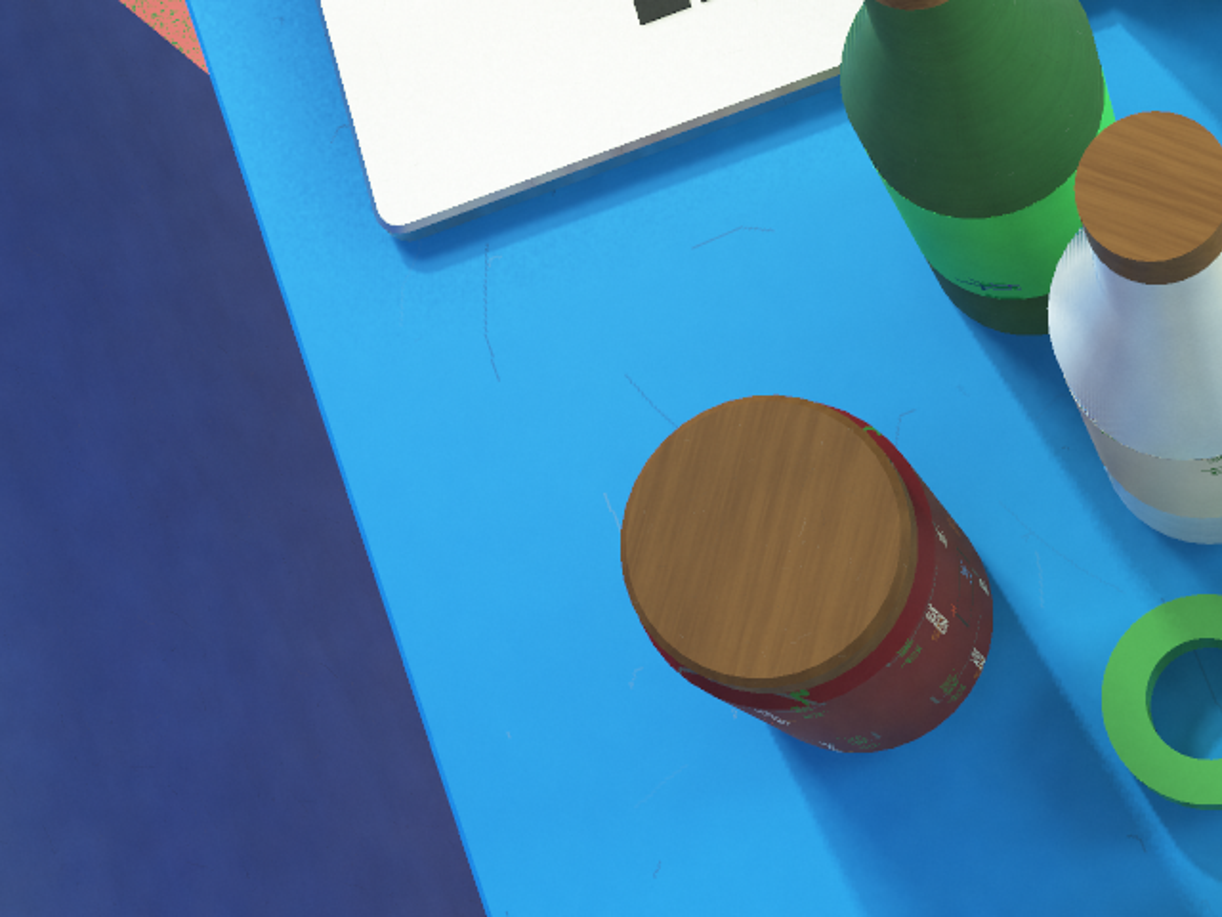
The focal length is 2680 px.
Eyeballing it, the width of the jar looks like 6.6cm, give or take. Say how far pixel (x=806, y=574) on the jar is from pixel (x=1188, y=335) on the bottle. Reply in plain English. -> It comes to 10.7cm.
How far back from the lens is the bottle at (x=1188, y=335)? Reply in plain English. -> Roughly 56cm.
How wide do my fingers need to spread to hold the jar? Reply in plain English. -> It measures about 7.3cm.
